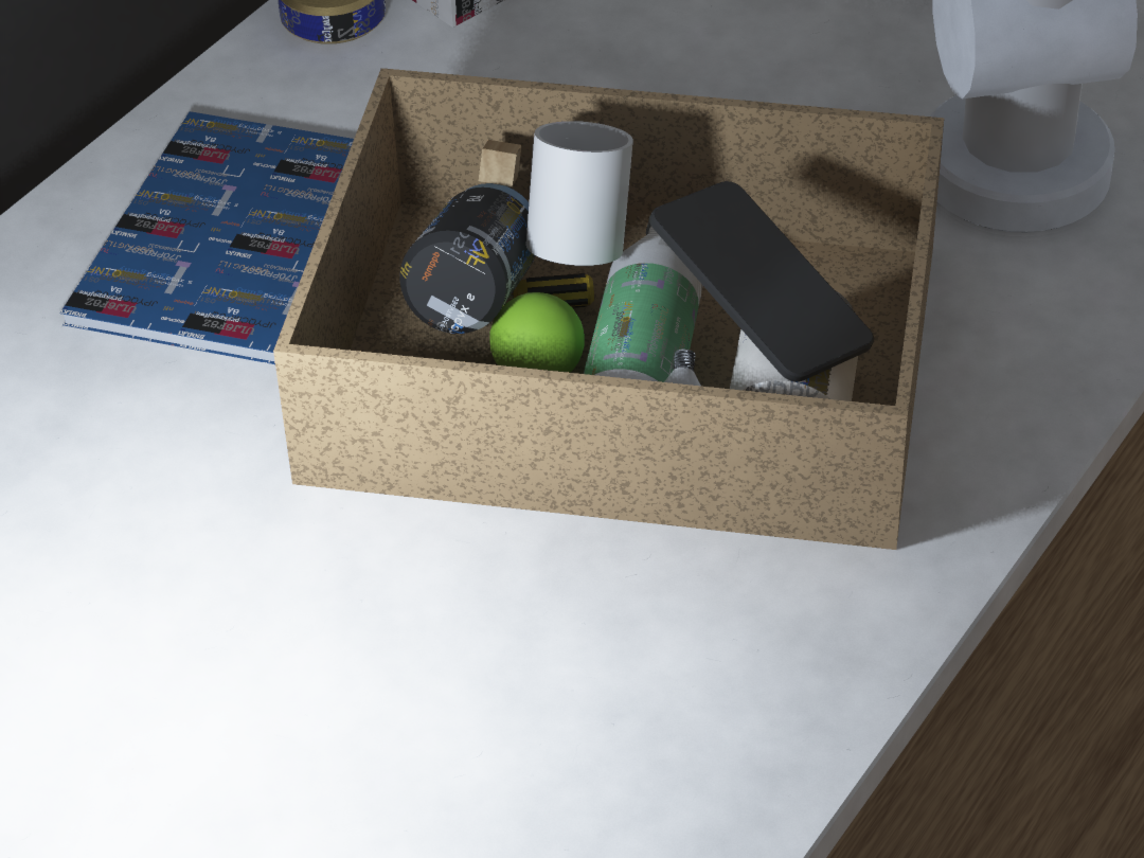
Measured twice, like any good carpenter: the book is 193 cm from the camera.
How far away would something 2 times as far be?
386 cm.

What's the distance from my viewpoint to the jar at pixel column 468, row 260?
About 177 cm.

